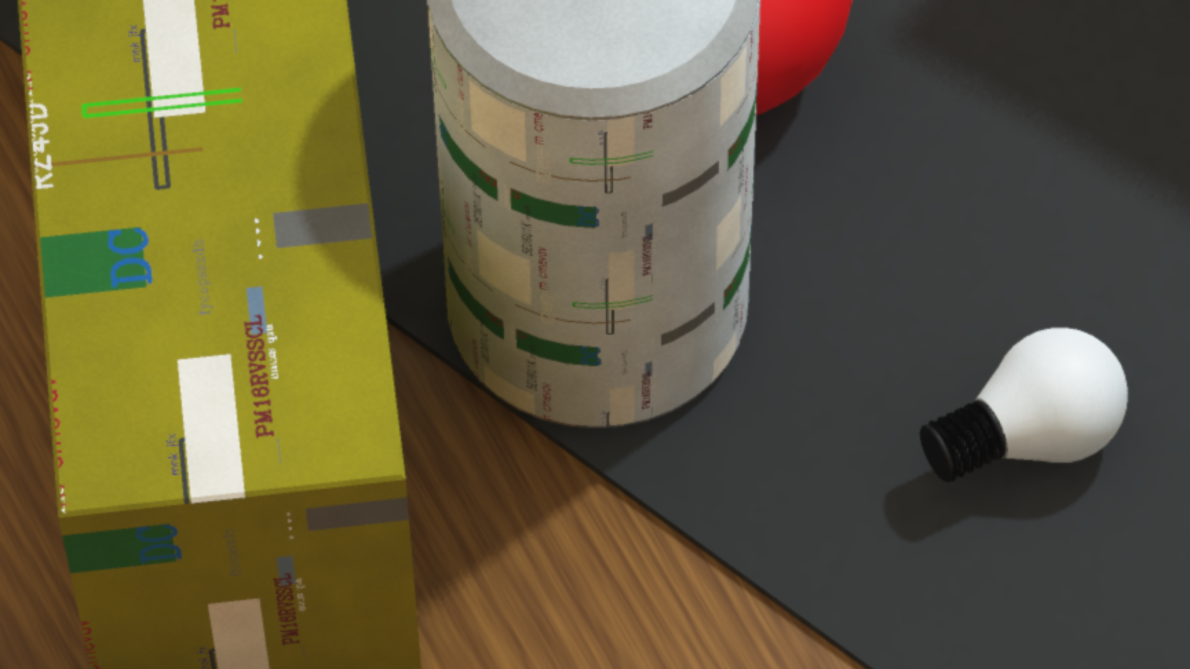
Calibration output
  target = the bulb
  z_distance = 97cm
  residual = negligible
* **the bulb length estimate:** 4cm
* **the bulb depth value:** 97cm
